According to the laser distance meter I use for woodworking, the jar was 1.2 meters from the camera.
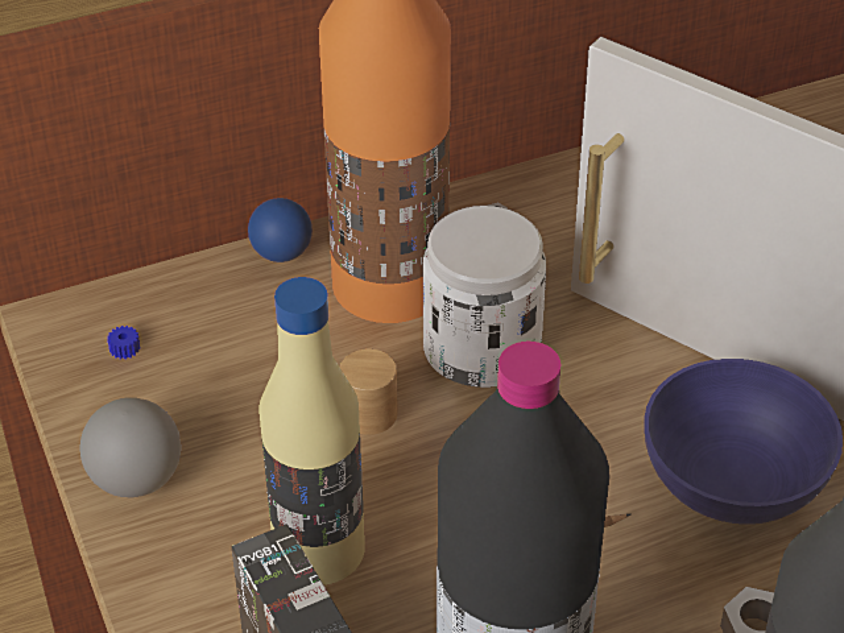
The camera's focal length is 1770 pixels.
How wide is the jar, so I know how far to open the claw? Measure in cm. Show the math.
Distance = 120.0 cm, as given
Endpoints: (423, 296), (543, 296)
Size in pixels = 543 - 423 = 120 px
Actual size = distance × size in pixels / focal length = 120.0 × 120 / 1770 = 8.1 cm
